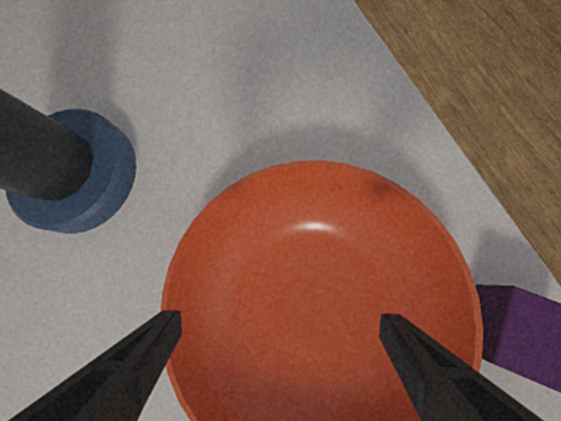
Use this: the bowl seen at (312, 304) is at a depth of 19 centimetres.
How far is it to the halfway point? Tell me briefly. That comes to 9.5 centimetres.
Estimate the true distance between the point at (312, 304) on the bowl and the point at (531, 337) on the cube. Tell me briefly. 10.5 centimetres
